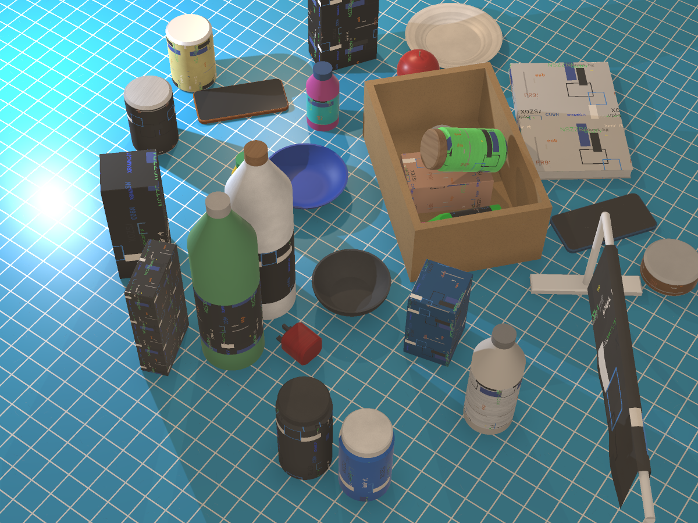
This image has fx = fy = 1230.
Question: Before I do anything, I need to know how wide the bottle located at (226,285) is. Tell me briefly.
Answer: 0.09 m, roughly.

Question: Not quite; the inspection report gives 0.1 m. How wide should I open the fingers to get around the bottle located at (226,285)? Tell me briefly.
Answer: Using the given value, 0.1 m.

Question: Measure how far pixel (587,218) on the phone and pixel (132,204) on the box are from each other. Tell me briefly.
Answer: Straight line: 0.79 m.

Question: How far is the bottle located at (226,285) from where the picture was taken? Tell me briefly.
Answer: The depth is 1.79 m.

